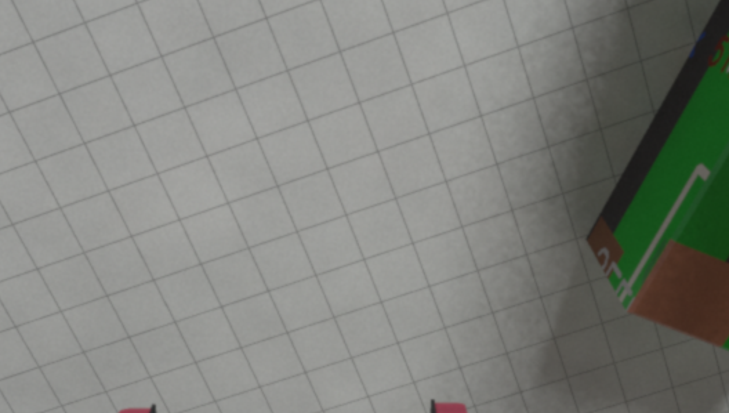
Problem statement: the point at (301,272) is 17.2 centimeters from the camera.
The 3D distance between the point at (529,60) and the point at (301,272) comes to 5.8 centimeters.
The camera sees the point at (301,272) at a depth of 17.2 centimeters.
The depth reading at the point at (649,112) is 16 centimeters.
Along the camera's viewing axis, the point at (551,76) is 15.7 centimeters out.
